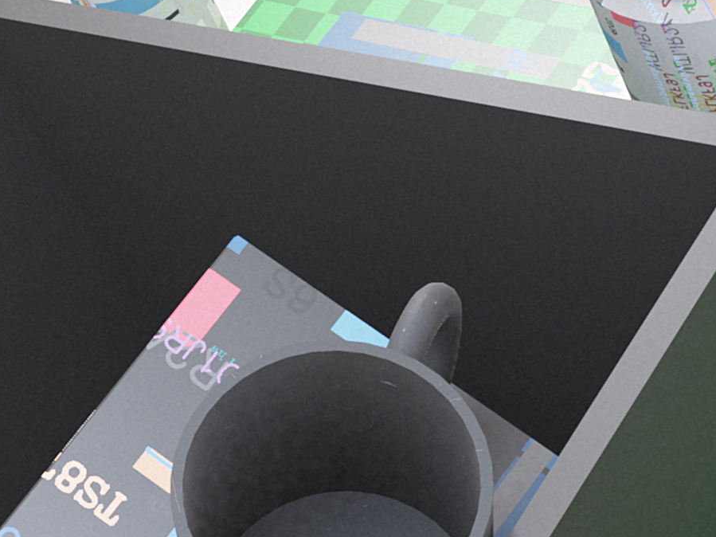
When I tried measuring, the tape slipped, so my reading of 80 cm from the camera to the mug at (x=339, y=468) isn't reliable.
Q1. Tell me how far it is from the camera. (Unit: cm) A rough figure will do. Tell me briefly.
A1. I'd estimate 86 cm.

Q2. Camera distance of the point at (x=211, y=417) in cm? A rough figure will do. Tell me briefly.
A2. Depth: 80 cm.

